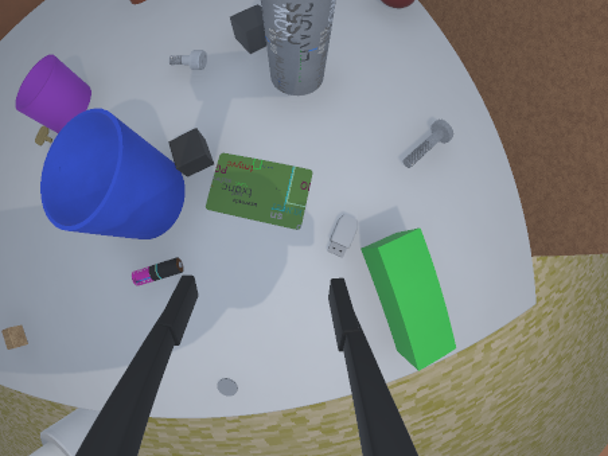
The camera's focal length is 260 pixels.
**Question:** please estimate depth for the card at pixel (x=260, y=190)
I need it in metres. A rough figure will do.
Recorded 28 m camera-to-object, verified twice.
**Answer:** I think there's been a mix-up: it looks like 0.22 m, not 28 m.

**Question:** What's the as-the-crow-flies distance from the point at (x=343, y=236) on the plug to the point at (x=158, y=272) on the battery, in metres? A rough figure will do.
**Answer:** 0.16 m

